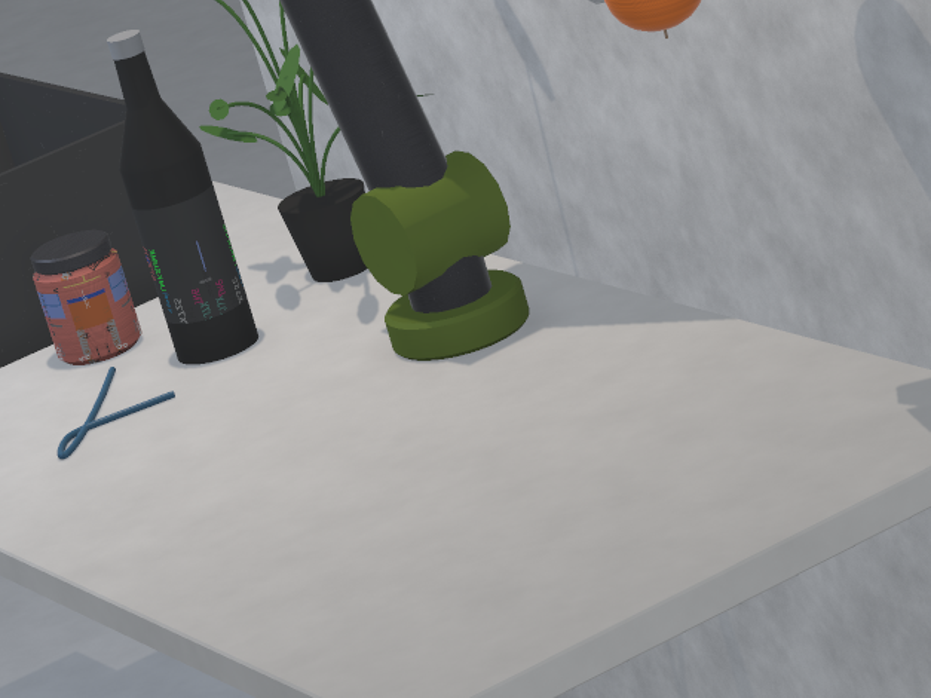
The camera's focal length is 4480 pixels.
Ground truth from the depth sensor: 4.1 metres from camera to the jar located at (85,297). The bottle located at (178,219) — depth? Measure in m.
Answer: 4 metres
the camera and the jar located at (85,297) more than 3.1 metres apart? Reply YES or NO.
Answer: YES
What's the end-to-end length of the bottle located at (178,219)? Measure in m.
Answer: 0.3 metres
